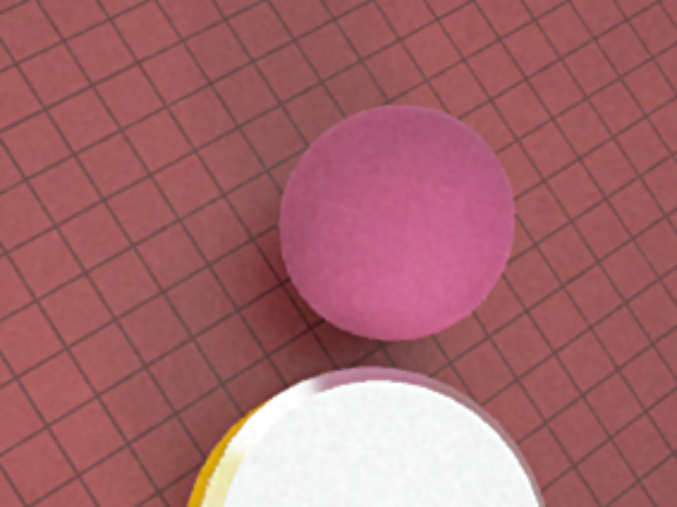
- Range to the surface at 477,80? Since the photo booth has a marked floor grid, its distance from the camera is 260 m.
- That 260 m doesn't fit this picture. I'd estimate 260 mm.
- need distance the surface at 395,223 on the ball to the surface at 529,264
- 83 mm
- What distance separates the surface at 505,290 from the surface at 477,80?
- 66 mm
